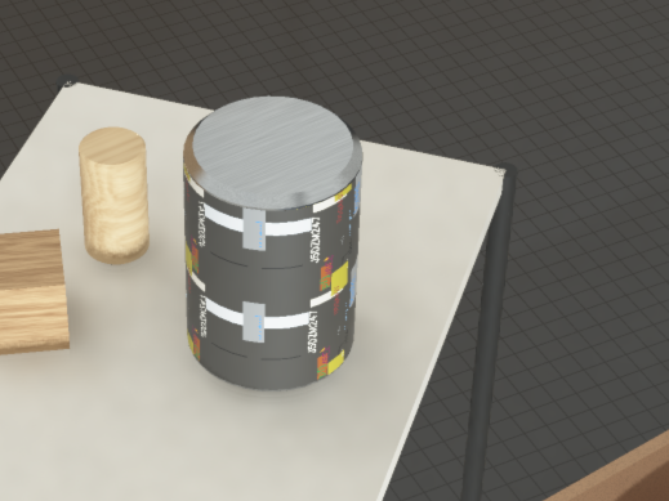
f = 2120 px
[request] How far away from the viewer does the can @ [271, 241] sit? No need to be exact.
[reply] Its depth is about 86cm.
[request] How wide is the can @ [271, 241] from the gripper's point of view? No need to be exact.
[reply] Around 7cm, I'd say.
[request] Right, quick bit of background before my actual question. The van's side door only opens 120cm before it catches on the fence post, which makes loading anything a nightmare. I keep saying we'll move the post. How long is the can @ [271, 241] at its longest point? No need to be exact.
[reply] Around 13cm, longest side.
